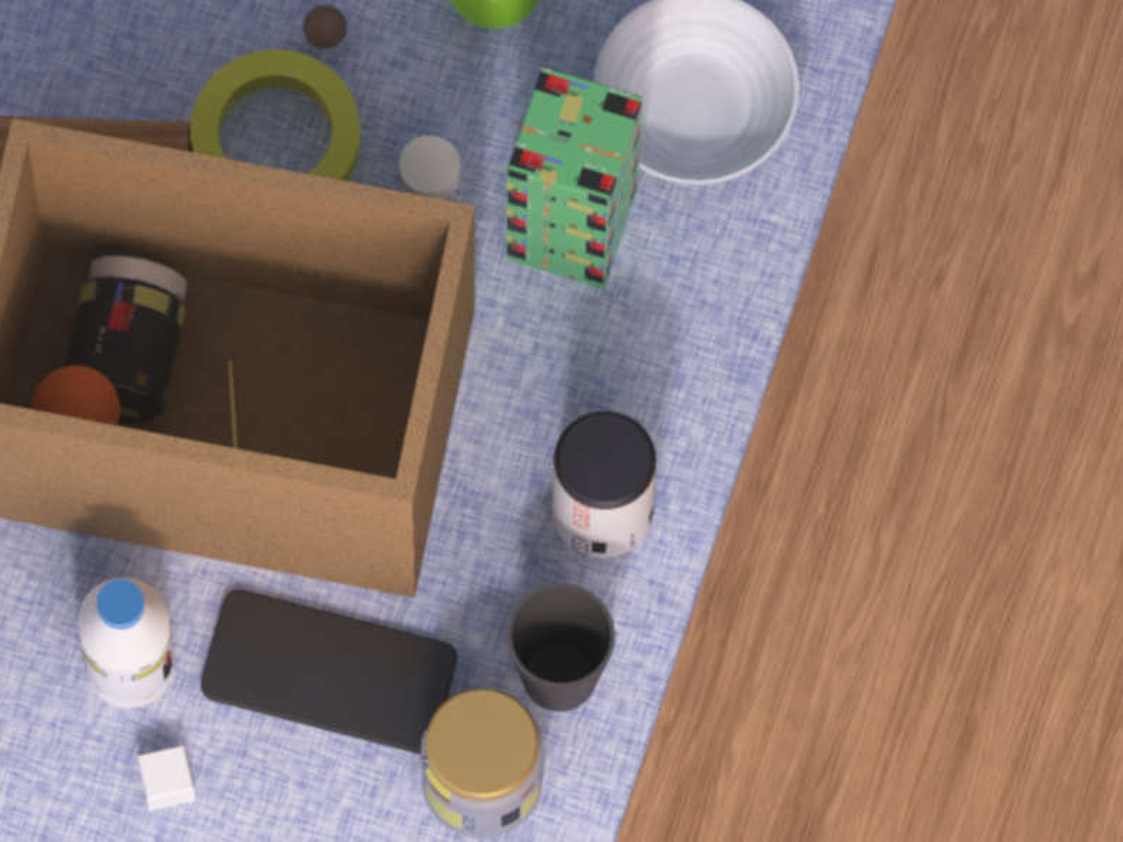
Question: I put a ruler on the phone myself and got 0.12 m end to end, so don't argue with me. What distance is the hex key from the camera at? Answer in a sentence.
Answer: Along the camera's viewing axis, the hex key is 4.04 m out.

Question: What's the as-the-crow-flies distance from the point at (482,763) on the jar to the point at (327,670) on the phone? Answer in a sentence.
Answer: From the point at (482,763) on the jar to the point at (327,670) on the phone it is 0.13 m.

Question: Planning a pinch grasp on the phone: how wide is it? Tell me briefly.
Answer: The true width of the phone is 0.06 m.

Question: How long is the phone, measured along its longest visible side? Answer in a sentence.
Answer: The span of the phone along its longest direction is 0.12 m.

